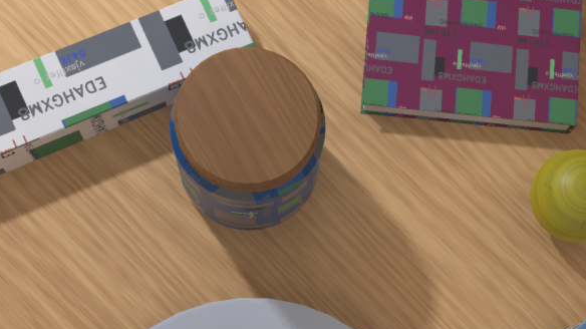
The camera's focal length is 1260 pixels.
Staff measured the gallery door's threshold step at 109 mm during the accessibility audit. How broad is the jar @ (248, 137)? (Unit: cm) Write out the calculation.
Distance ≈ 67.5 cm
Opposite edges: (176, 156), (324, 119)
Span in pixels = √((324 − 176)² + (156 − 119)²) = 153 px
True span = distance × span in pixels / focal length = 67.5 × 153 / 1260 = 8.2 cm
